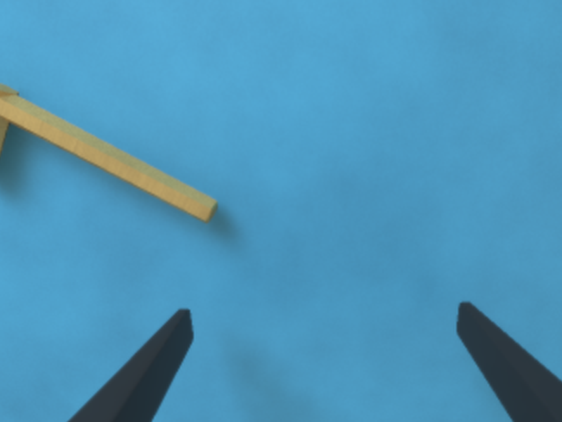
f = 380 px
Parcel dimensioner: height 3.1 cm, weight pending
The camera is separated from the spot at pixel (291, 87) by 12.7 cm.
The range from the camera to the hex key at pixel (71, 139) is 13.1 cm.
